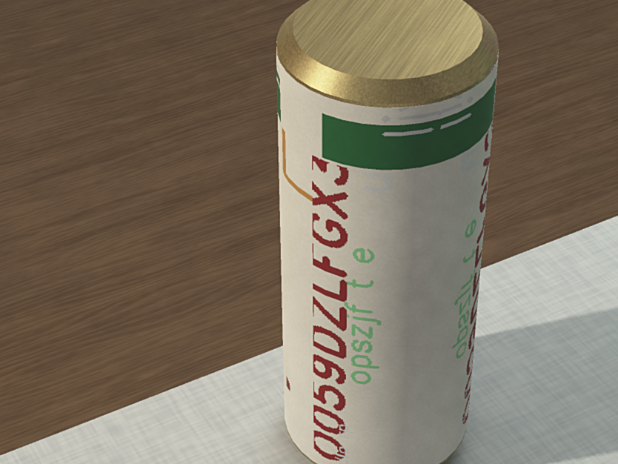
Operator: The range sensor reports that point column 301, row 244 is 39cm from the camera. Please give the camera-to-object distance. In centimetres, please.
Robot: 39cm.
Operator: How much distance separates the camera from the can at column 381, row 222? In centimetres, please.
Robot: 37.3cm.
